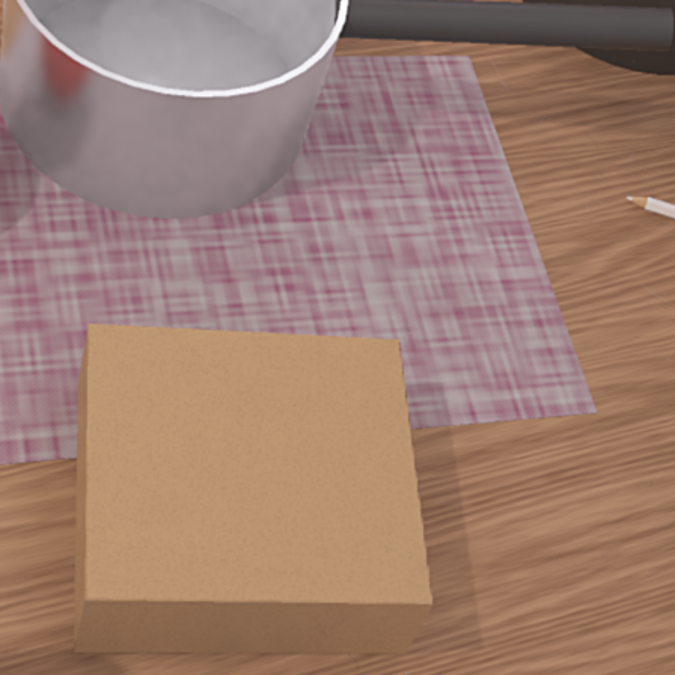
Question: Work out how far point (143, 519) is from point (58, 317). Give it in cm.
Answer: 14.7

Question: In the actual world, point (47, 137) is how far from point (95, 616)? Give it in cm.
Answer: 26

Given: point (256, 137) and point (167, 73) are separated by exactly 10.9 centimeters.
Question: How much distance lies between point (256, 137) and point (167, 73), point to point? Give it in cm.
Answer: 10.9

